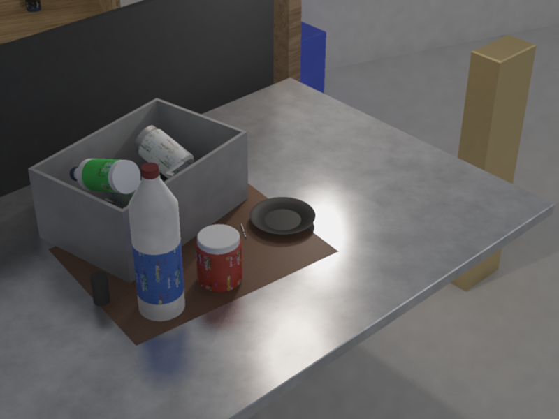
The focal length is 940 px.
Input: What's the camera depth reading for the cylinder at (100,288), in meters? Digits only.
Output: 1.77
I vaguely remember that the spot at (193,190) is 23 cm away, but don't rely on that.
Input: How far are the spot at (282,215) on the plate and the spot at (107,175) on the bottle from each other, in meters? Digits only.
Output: 0.42
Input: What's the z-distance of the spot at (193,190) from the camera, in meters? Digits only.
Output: 1.92
